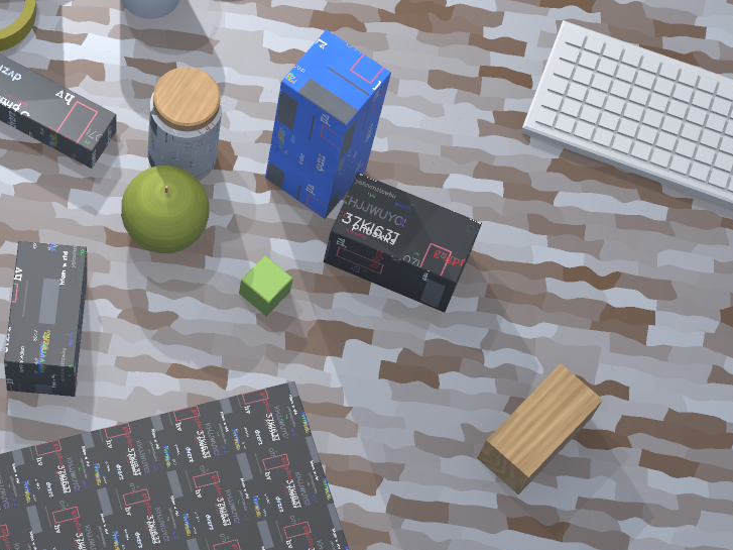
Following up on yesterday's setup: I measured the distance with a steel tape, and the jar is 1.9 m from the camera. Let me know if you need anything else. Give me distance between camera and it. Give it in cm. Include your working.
Depth = 190.0 cm, as given
There's nothing to calculate: the depth is 190.0 cm.
